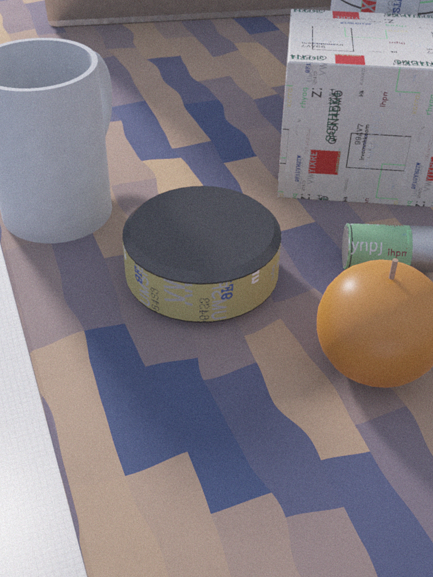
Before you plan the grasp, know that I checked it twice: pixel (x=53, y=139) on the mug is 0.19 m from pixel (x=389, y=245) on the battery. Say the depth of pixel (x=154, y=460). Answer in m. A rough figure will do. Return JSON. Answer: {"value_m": 0.32}
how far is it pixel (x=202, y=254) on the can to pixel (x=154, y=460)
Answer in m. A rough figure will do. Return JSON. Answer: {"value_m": 0.11}
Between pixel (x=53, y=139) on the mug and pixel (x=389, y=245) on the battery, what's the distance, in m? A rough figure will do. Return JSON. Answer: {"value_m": 0.19}
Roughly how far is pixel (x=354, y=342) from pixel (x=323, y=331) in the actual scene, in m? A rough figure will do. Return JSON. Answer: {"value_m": 0.02}
